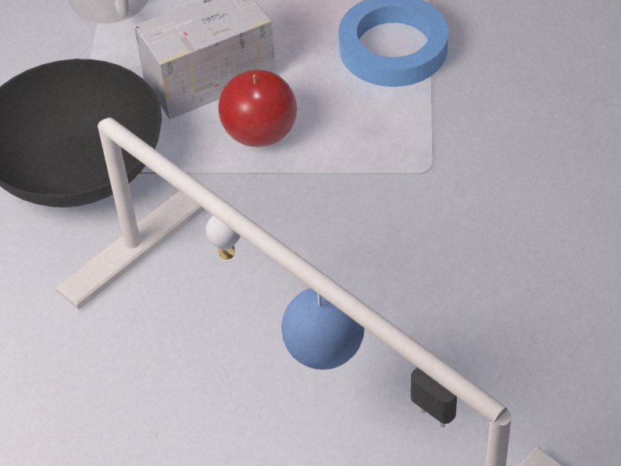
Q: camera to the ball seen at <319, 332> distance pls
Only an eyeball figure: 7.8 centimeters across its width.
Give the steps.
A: Real span: about 6.3 cm
Endpoints: (285, 310), (349, 358)
Span in the image = sqrt((349 - 285)^2 + (358 - 310)^2) = 80 px
Focal length: about 1460 px
Distance = focal length * real span / span in the image = 1460 * 6.3 / 80 = 115.0 cm
